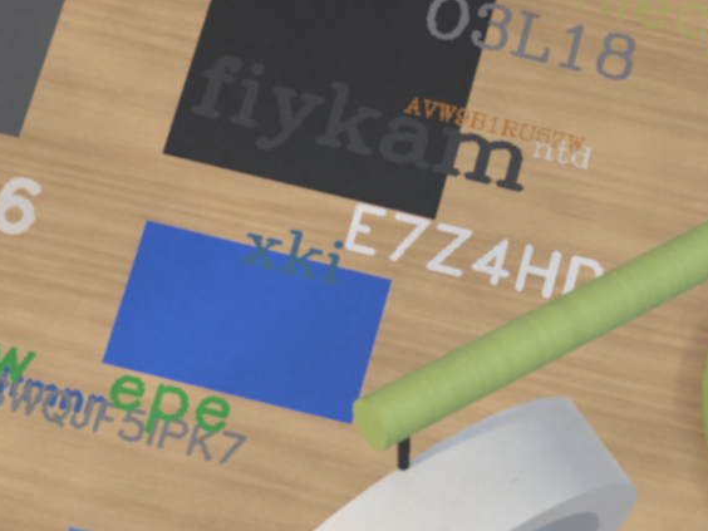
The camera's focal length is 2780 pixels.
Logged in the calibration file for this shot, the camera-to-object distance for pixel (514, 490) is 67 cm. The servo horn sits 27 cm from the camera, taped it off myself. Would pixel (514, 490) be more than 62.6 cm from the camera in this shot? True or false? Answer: true
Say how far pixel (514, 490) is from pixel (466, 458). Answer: I get 1.4 cm.
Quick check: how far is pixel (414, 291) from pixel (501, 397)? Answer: Straight line: 5 cm.
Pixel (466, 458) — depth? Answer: 67.2 cm from the camera.
